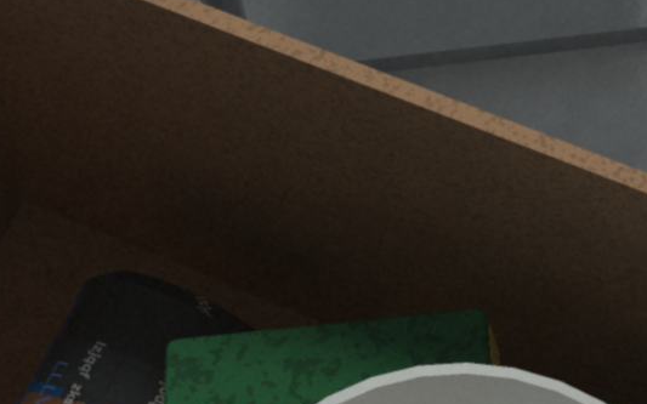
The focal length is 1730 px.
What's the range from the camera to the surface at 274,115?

51.8 centimeters

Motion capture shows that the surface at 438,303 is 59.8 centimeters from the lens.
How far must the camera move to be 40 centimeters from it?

19.8 centimeters

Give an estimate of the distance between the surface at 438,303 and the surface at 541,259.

8.2 centimeters

